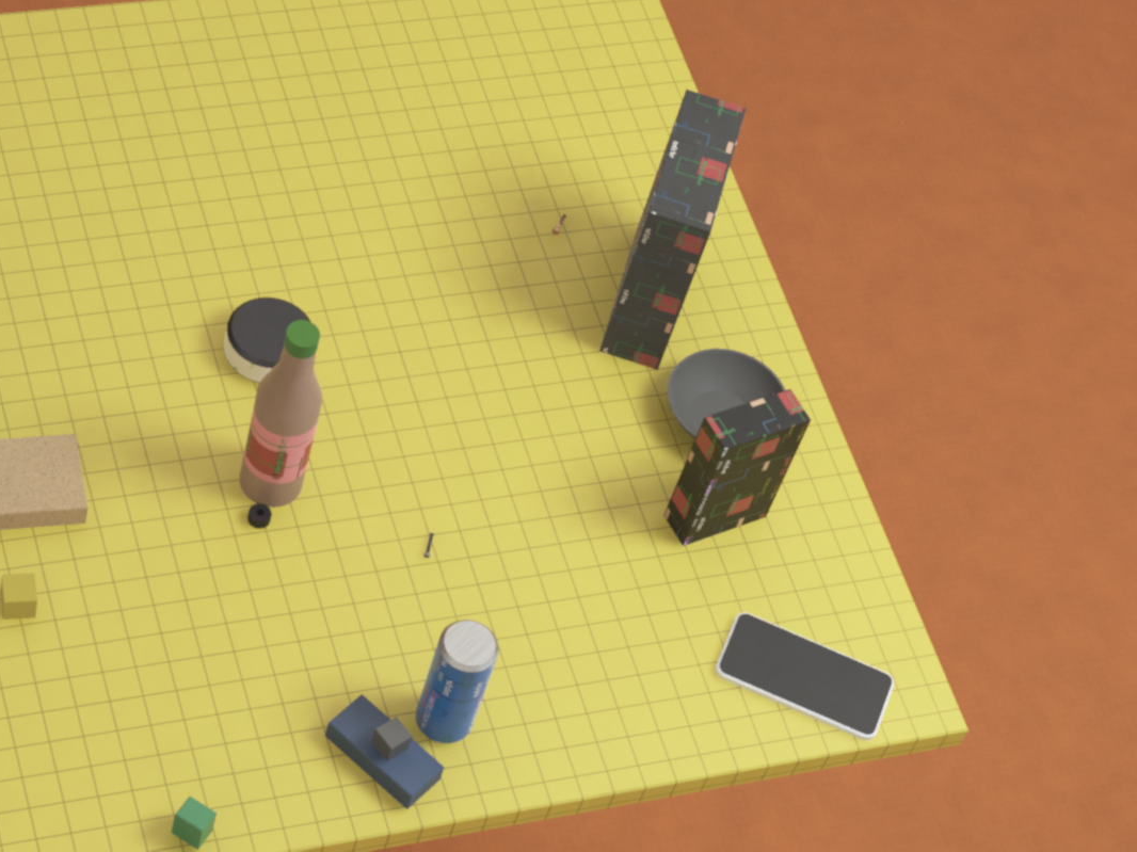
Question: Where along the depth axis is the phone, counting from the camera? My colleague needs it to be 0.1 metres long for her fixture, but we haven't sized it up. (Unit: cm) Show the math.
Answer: Real size ~ 15.8 cm
Edge pixels: (726, 642), (884, 710)
Size in pixels = sqrt((884 - 726)**2 + (710 - 642)**2) = 172 px
Focal length ~ 3010 px
Distance = focal length * real size / size in pixels = 3010 * 15.8 / 172 = 276.5 cm
